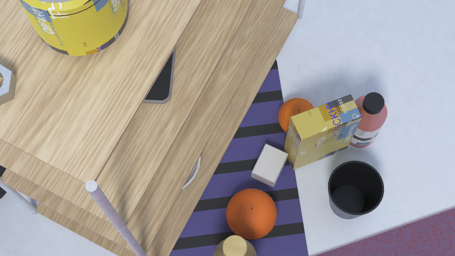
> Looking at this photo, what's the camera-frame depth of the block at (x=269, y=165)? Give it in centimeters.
Looks like 119.1 cm.
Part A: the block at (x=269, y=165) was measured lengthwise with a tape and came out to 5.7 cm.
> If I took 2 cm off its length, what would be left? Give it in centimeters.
That comes to 3.7 cm.
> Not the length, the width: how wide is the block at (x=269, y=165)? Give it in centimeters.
4 cm
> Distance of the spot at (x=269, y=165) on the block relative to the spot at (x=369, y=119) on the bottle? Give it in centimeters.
It comes to 17.2 cm.
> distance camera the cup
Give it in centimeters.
The depth is 120.2 cm.
